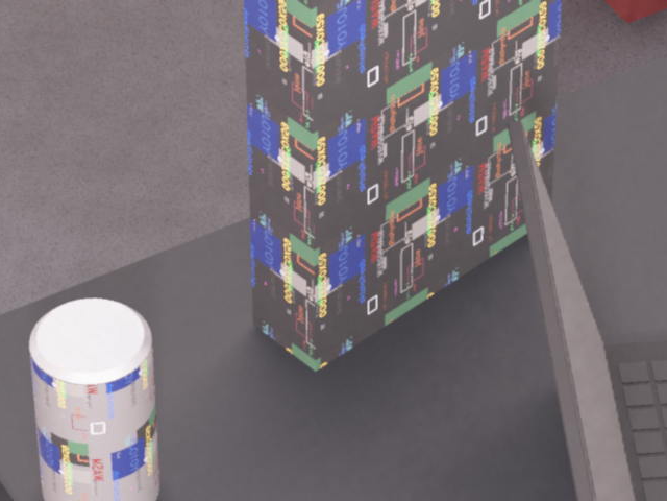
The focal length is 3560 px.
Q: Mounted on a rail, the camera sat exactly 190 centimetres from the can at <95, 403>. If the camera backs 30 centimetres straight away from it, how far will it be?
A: 220 centimetres
